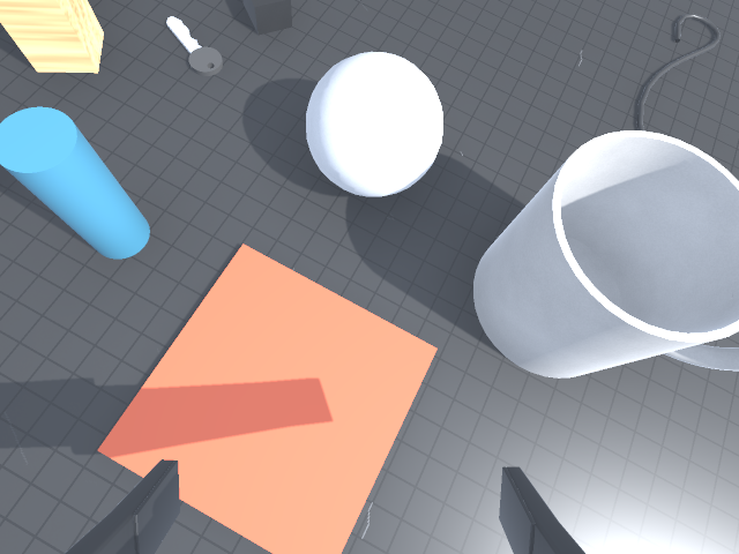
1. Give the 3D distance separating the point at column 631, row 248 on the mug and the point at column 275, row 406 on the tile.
approximately 187 millimeters
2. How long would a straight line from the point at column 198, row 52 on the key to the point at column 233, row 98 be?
approximately 36 millimeters
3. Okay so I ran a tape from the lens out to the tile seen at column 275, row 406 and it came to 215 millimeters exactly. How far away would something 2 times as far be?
430 millimeters
